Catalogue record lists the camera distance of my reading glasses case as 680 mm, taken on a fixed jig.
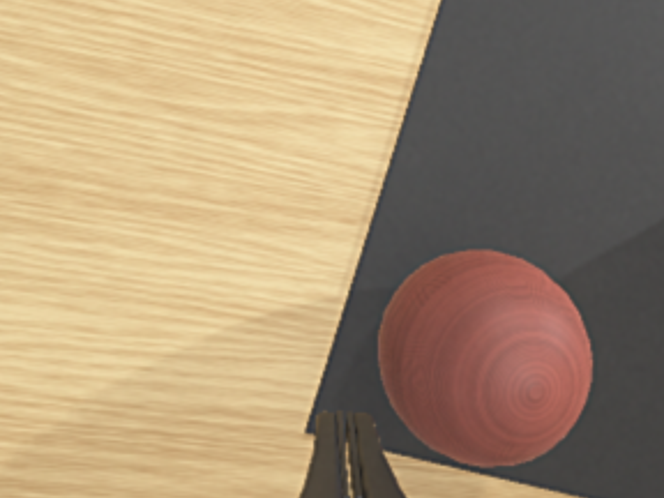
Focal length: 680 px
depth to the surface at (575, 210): 227 mm
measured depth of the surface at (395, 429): 225 mm
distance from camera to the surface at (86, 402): 201 mm
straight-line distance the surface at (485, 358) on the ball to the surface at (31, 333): 124 mm
